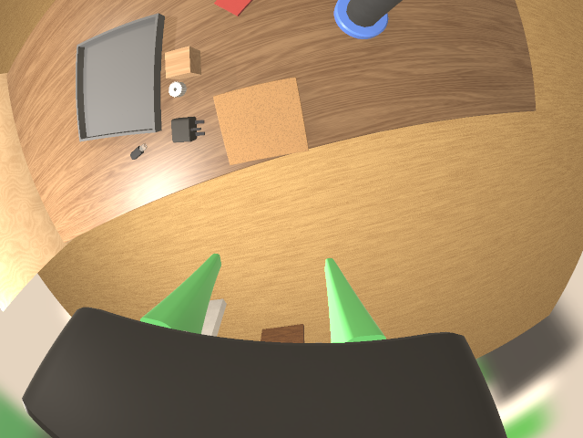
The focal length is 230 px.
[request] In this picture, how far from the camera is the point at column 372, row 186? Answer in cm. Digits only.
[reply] 138.1
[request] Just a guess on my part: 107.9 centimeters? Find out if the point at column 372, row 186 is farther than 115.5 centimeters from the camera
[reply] Yes.
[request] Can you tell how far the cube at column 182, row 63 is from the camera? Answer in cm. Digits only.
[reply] 28.4
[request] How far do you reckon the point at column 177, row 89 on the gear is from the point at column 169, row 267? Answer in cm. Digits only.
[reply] 178.2
